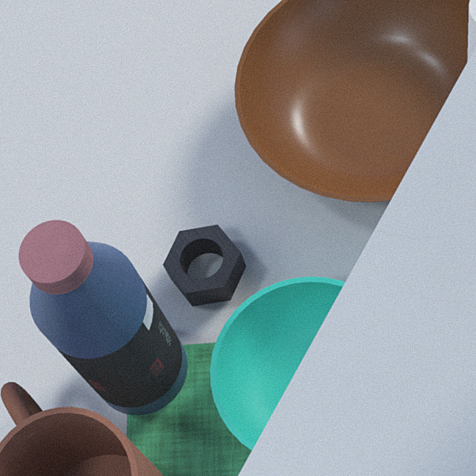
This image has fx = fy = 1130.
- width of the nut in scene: 3.9 cm
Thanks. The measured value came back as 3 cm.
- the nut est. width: 3 cm
